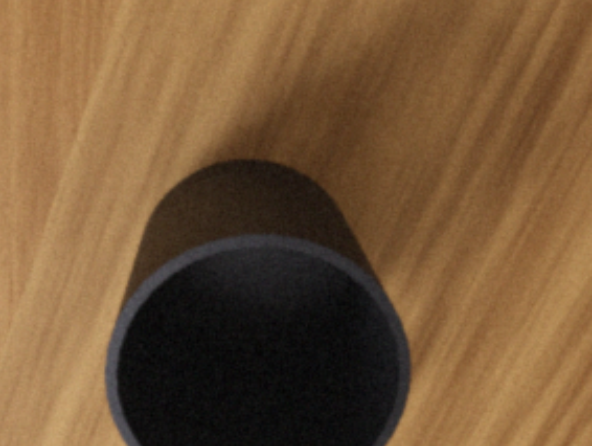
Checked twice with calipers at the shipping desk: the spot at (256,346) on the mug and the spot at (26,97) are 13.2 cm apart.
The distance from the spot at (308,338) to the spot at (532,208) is 10.2 cm.
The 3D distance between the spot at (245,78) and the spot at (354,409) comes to 12.5 cm.
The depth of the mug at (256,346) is 31.4 cm.
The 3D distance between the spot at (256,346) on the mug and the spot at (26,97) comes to 13.2 cm.
